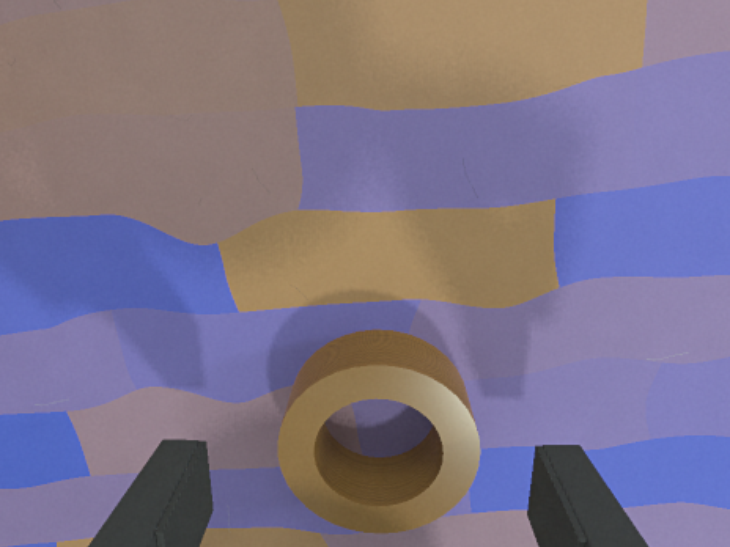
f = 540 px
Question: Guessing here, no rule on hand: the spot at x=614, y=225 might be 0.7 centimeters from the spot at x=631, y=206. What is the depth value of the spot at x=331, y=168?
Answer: Approx. 12.9 centimeters.

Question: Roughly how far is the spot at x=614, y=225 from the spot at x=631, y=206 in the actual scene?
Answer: Approx. 0.6 centimeters.

